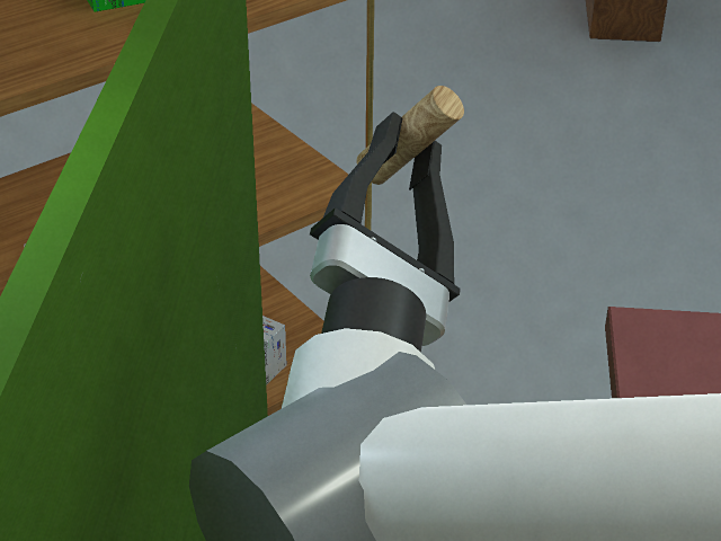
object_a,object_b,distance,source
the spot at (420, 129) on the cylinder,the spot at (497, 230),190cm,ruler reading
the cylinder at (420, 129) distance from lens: 80.4cm
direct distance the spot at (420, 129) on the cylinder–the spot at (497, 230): 190cm
